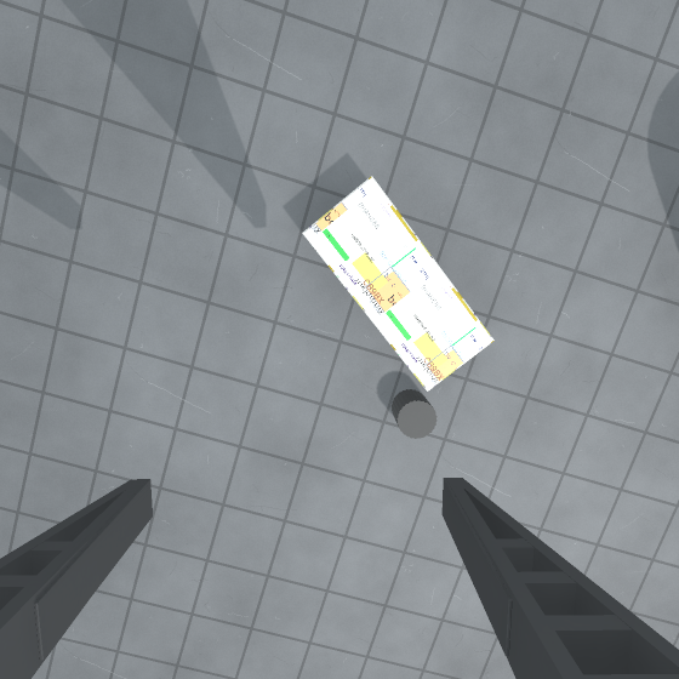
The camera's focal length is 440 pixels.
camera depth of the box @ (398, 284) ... 22.5 centimeters.
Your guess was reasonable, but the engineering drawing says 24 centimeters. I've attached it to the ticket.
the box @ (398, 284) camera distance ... 24 centimeters.
